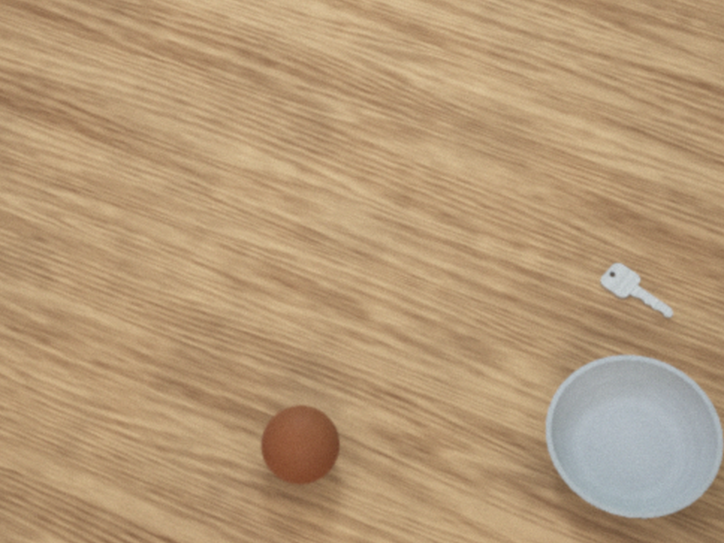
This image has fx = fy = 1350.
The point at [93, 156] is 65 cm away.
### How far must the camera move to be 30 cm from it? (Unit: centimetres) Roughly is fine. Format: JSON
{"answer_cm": 35}

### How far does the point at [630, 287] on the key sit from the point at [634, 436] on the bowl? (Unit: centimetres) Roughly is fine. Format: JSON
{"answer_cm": 7}

